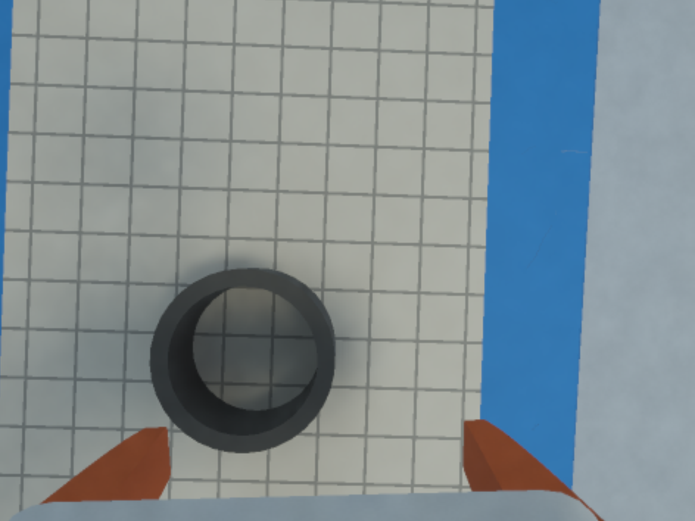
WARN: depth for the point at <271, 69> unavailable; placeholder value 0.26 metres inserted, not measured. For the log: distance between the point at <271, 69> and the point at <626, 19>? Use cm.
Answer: ~108.8 cm
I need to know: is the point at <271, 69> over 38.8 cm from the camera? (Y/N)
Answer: N
